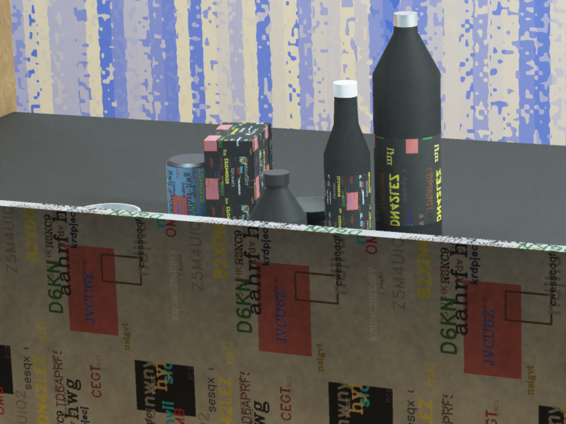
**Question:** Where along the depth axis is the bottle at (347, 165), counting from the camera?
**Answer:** Roughly 8.5 feet

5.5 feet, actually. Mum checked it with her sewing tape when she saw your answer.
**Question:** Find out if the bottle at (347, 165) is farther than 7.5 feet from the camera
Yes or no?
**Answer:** No

